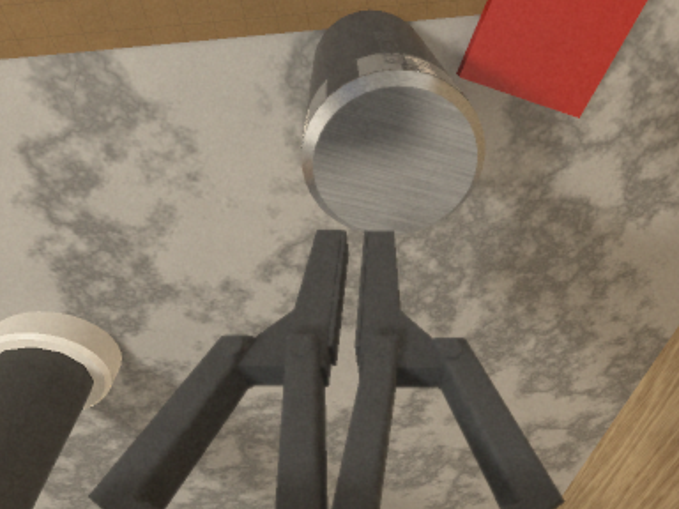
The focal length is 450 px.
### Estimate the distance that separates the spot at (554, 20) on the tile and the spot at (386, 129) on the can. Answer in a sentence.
In the real scene, the spot at (554, 20) on the tile and the spot at (386, 129) on the can are separated by 15.8cm, point to point.

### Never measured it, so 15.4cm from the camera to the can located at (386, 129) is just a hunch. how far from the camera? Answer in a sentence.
The range from the camera to the can located at (386, 129) is 14.3cm.

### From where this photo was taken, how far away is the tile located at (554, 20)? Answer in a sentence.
The distance between the lens and the tile located at (554, 20) is 21.9cm.

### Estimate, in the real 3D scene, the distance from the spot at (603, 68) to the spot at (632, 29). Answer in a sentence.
The direct distance between the spot at (603, 68) and the spot at (632, 29) works out to 2.9cm.

